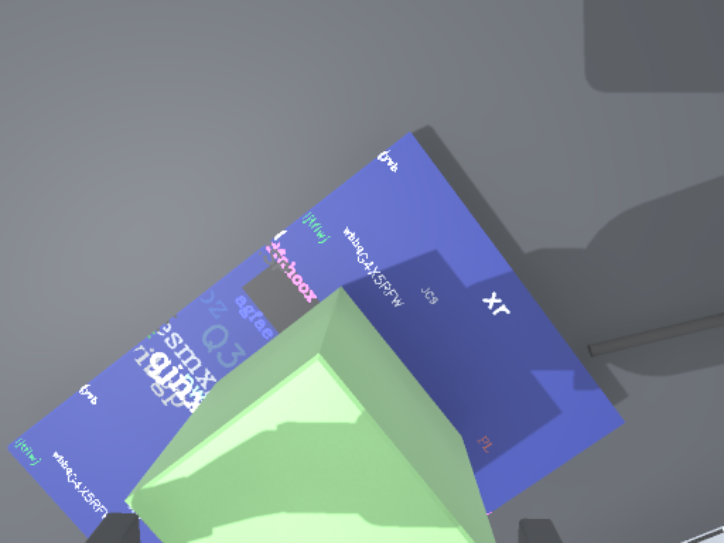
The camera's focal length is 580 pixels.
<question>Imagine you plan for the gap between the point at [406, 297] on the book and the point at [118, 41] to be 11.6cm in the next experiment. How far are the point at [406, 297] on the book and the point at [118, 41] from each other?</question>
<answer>14.3cm.</answer>
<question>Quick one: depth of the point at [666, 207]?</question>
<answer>22.2cm.</answer>
